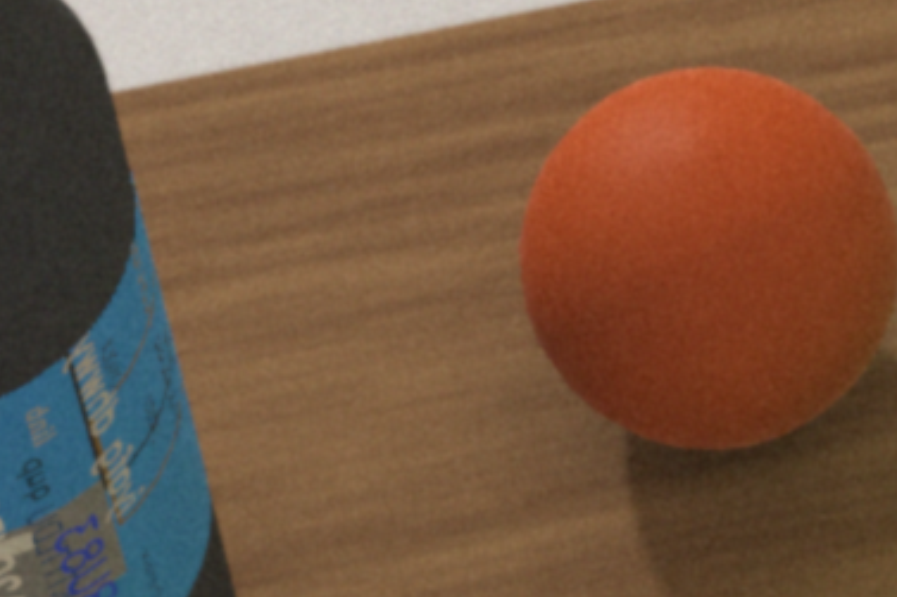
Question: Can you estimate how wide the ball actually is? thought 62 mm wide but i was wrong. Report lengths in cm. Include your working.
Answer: Depth ≈ 70.3 cm
Edges: (563, 141), (858, 378)
Size in the image = √((858 - 563)² + (378 - 141)²) = 378 px
Focal length ≈ 4720 px
True size = depth · size in the image / focal length = 70.3 · 378 / 4720 = 5.6 cm
